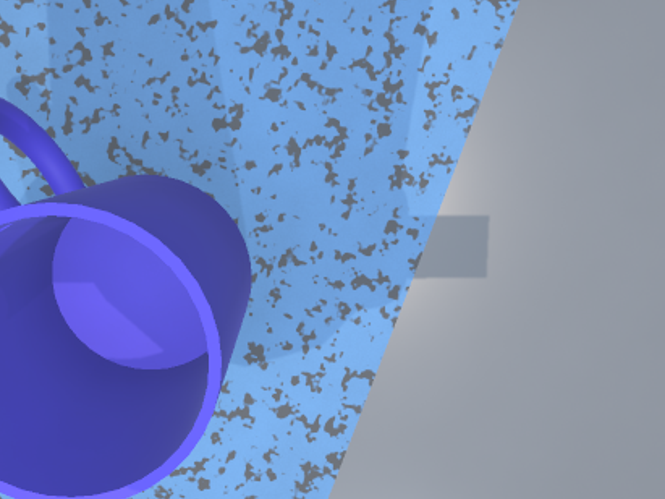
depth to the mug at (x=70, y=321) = 24 cm
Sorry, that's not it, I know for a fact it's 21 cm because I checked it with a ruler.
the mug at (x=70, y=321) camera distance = 21 cm
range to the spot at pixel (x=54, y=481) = 15 cm
